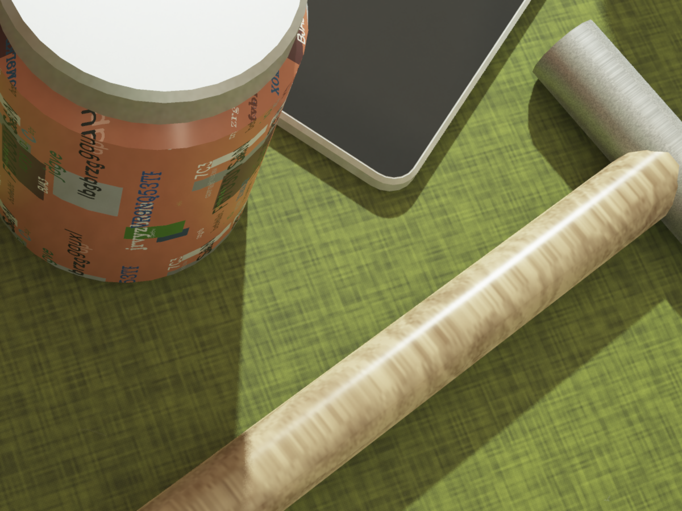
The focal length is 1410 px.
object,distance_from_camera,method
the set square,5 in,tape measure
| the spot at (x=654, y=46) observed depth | 20 in |
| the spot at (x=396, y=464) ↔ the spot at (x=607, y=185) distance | 4 in |
